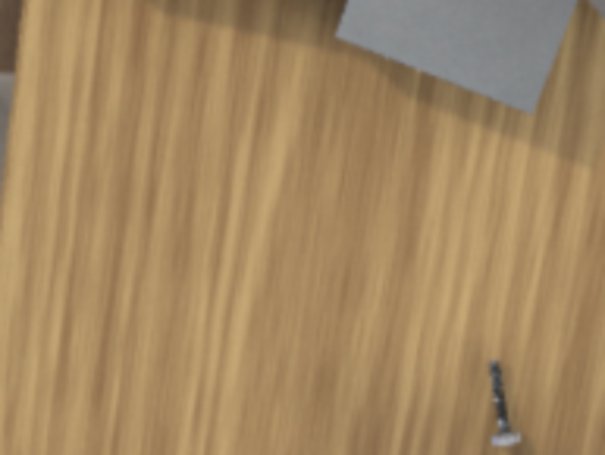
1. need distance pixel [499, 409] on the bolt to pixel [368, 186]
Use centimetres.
around 6.2 centimetres
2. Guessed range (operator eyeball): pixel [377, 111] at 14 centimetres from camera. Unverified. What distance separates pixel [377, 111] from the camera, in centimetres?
around 30.8 centimetres
